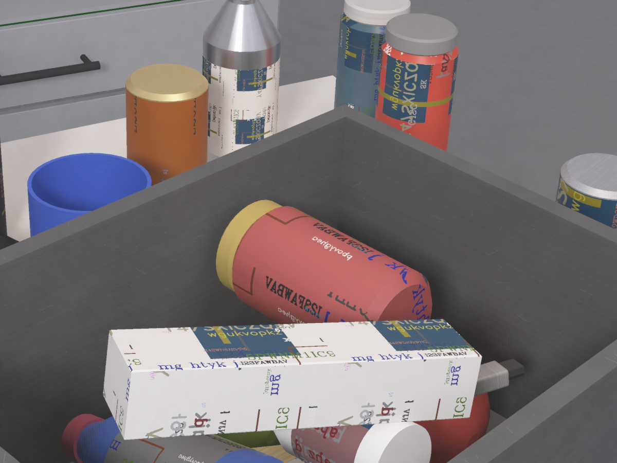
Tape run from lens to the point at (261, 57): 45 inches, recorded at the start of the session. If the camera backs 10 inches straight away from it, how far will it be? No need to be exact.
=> Going by the figure you gave, it's 55 inches.
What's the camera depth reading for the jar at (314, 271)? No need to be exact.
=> That's 32 inches.
